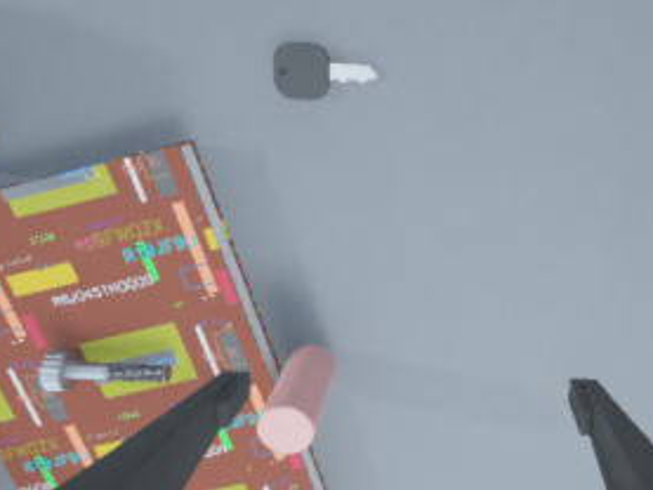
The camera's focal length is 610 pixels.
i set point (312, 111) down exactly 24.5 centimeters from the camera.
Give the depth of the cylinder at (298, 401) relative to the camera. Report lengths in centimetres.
24.2 centimeters

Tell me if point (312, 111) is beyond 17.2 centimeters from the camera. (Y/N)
Y

